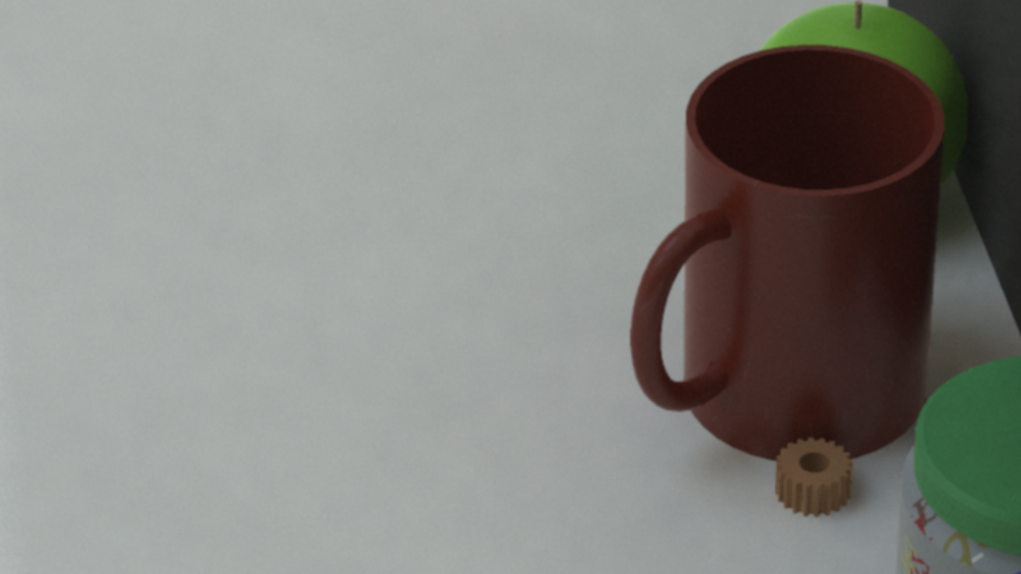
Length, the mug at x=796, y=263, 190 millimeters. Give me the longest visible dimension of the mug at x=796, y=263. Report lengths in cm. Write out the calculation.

Real size ≈ 19.0 cm (from the question)
Answer: 19.0 cm
